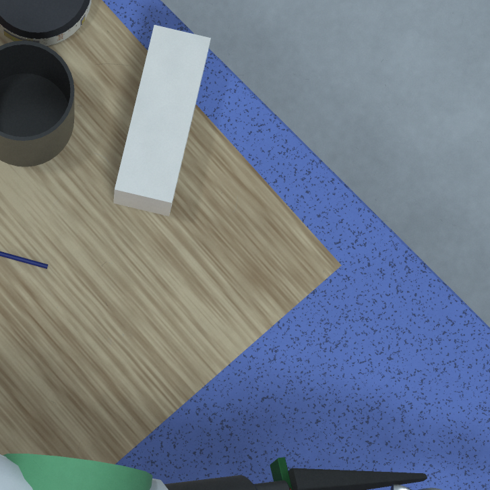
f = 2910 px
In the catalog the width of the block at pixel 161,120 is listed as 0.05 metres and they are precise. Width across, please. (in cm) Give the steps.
Physical size = 5.0 cm (from the question)
No estimate is needed, so the answer is 5.0 cm.
